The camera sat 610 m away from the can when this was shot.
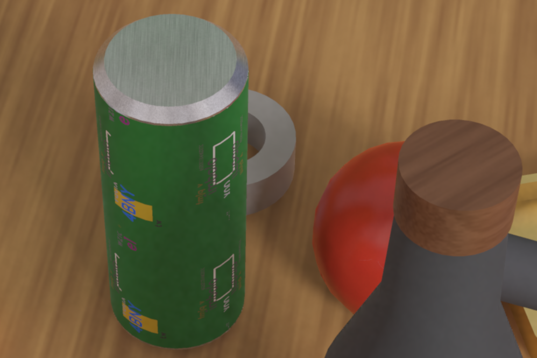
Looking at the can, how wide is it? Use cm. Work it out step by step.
610 m can't be right, so I'll go by the picture.
Depth ≈ 61.0 cm
Opposite edges: (101, 181), (246, 181)
Span in the image = 246 - 101 = 145 px
Focal length ≈ 1710 px
True span = depth · span in the image / focal length = 61.0 · 145 / 1710 = 5.2 cm
